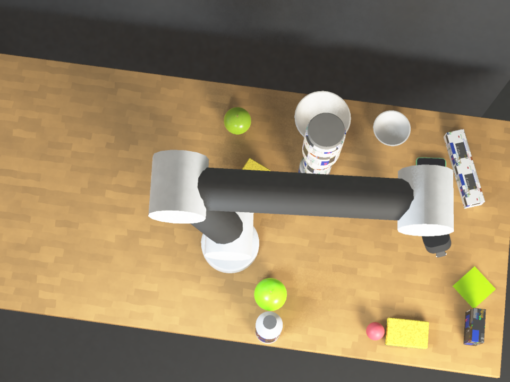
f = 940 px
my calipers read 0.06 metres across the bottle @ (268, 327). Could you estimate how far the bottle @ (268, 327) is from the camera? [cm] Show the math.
Real span = 6.0 cm, as given
Endpoints: (255, 324), (281, 329)
Apparent span = √((281 - 255)² + (329 - 324)²) = 26 px
Distance = focal length × real span / apparent span = 940 × 6.0 / 26 = 216.9 cm
